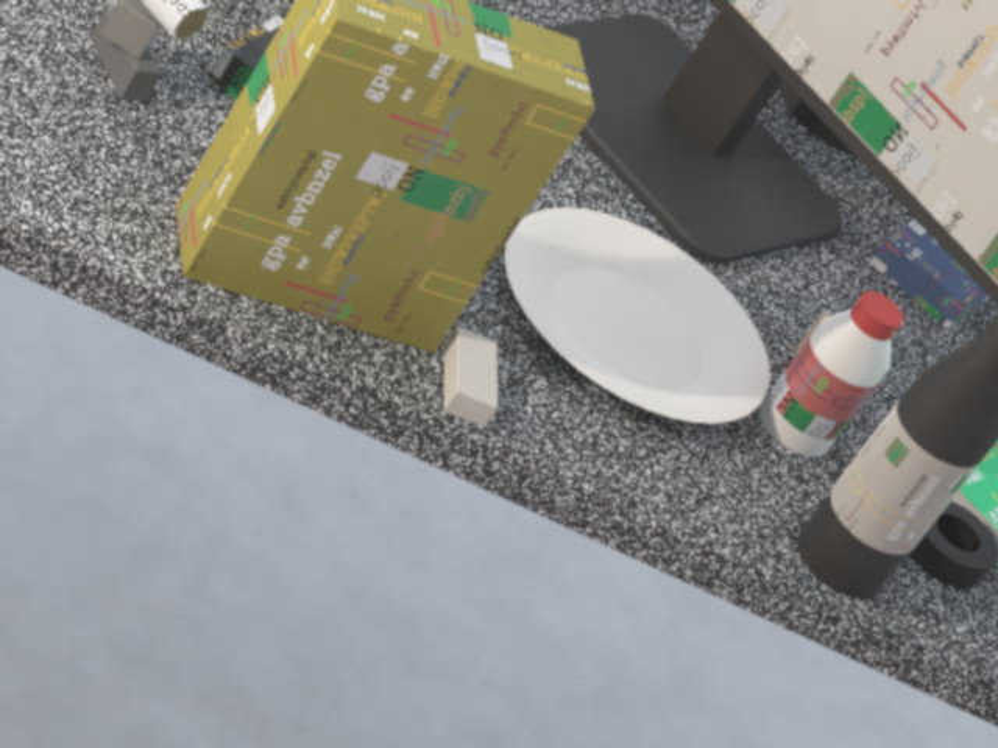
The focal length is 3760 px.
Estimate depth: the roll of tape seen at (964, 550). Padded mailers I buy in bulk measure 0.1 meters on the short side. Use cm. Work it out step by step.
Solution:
True span ≈ 4.5 cm
Endpoints: (929, 527), (987, 572)
Span in the image = sqrt((987 - 929)^2 + (572 - 527)^2) = 73 px
Depth = focal length * true span / span in the image = 3760 * 4.5 / 73 = 231.8 cm
